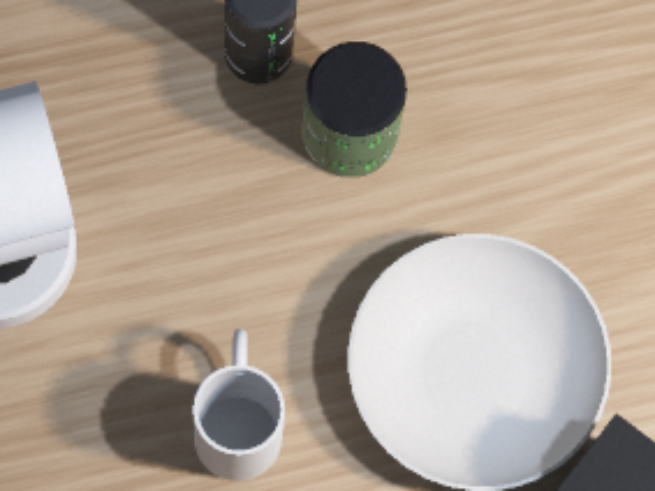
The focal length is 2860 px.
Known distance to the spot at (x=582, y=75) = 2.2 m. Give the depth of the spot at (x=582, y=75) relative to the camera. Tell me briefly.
The depth is 2.2 m.
